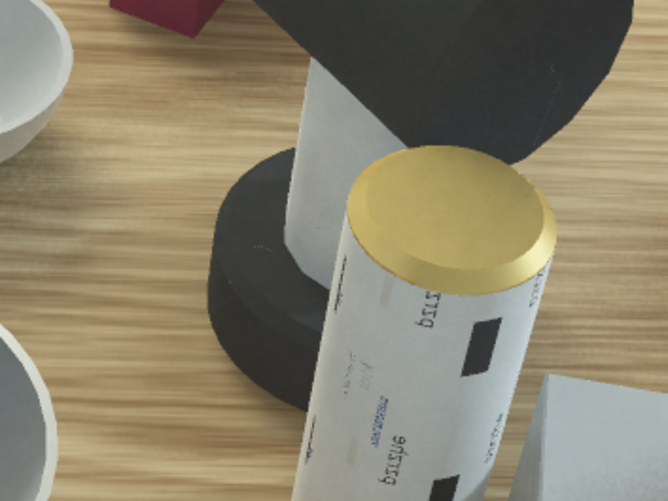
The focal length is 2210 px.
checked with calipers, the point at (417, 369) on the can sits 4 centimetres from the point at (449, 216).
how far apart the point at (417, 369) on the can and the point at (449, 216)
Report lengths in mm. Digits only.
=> 40
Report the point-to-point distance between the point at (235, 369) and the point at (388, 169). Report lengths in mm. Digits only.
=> 147
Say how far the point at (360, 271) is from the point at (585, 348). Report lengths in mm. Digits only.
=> 184
